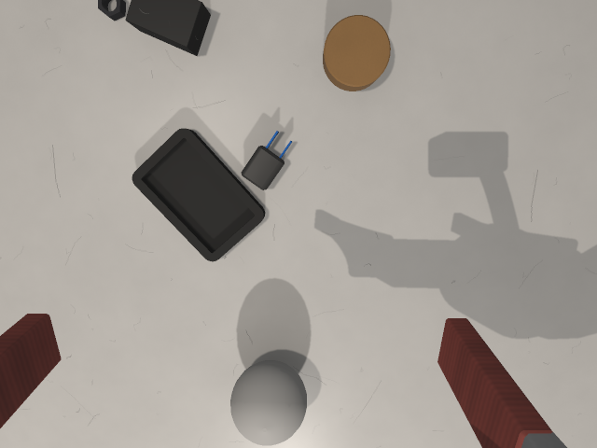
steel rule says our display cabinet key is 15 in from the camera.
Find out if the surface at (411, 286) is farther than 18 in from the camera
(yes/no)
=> no
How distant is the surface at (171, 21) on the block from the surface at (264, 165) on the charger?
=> Straight line: 4.6 in.
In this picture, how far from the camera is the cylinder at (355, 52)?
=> Maybe 9.7 in.
